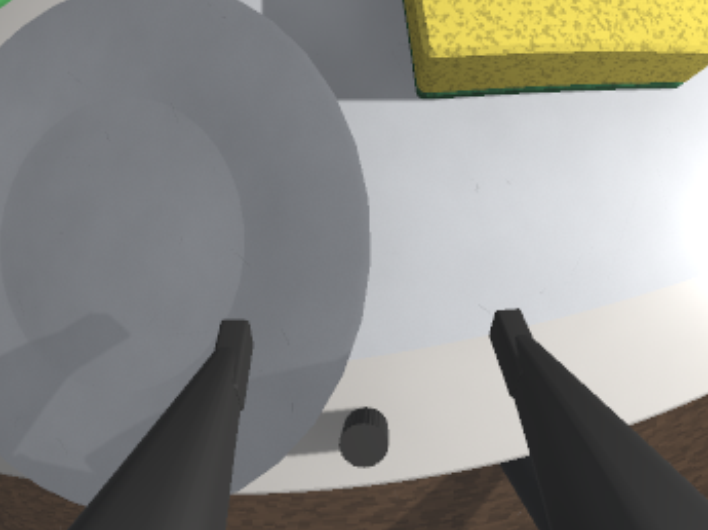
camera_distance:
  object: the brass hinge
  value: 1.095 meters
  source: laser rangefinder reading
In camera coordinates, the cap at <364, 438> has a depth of 0.143 meters.
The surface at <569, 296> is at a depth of 0.156 meters.
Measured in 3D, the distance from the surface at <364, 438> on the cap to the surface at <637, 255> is 0.114 meters.
